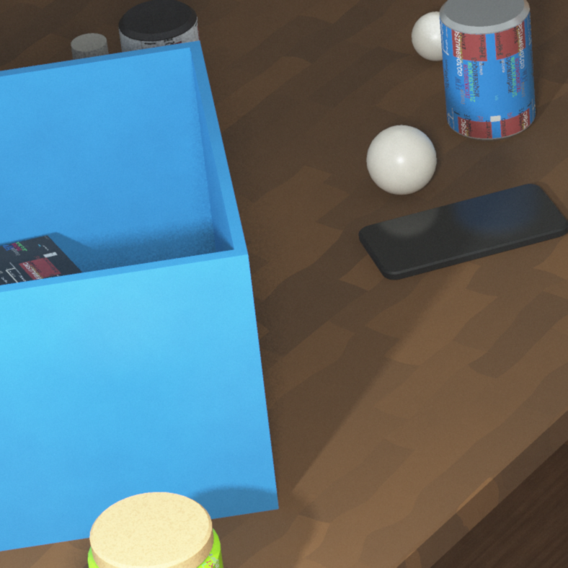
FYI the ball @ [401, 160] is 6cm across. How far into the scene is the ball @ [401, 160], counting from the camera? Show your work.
Physical span ~ 6.0 cm (your figure)
Endpoints: (367, 160), (435, 160)
Span in pixels = 435 - 367 = 68 px
Focal length ~ 3070 px
Distance from the camera = focal length * physical span / span in pixels = 3070 * 6.0 / 68 = 270.9 cm
